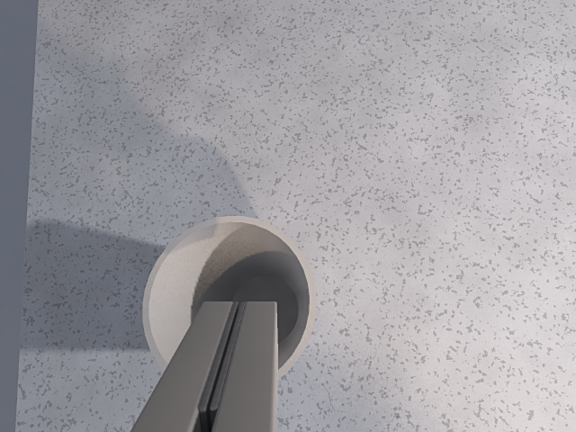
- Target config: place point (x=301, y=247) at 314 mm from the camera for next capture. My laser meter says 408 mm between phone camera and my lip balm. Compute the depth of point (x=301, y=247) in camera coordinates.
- 265 mm
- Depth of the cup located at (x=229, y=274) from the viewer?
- 230 mm
